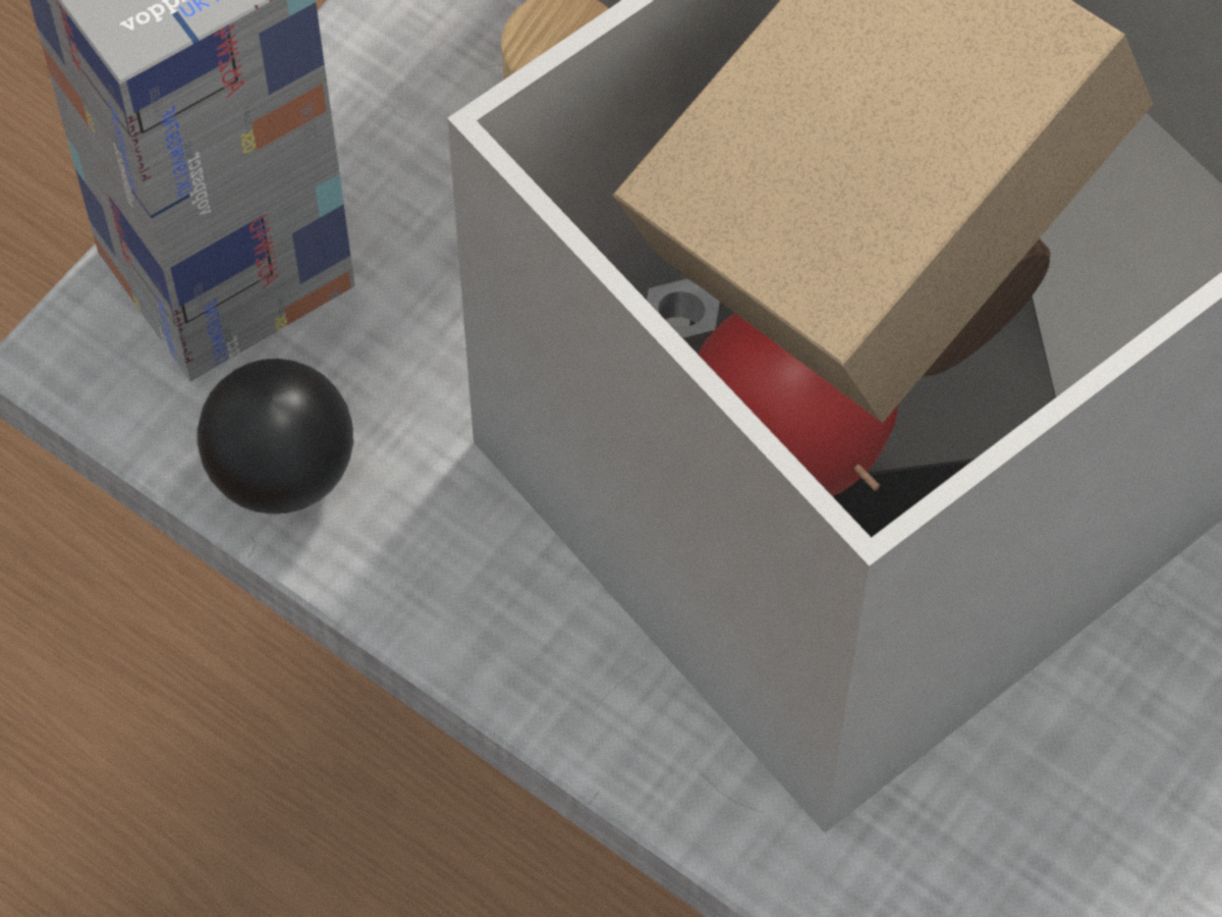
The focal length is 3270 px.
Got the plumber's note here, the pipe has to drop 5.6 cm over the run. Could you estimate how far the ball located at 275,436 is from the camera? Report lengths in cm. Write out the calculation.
Physical size ≈ 5.6 cm
Edge pixels: (197, 436), (352, 436)
Apparent size = 352 - 197 = 155 px
Distance from the camera = focal length * physical size / apparent size = 3270 * 5.6 / 155 = 118.1 cm
